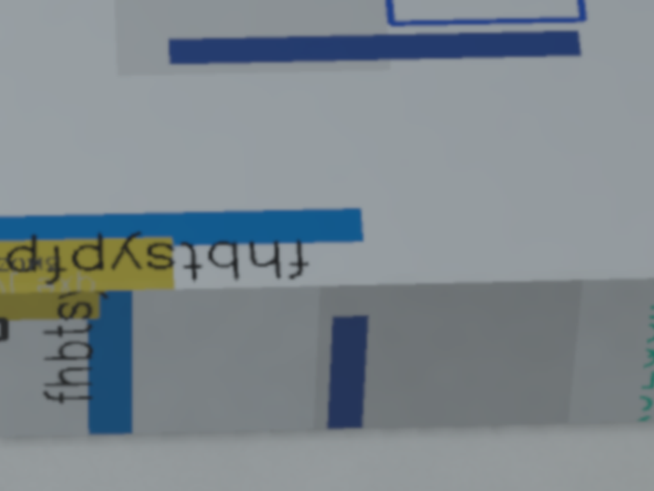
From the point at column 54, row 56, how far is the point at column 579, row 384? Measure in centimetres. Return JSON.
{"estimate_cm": 8}
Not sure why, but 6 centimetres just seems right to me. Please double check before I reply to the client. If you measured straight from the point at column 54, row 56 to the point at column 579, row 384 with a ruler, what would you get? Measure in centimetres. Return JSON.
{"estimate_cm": 8}
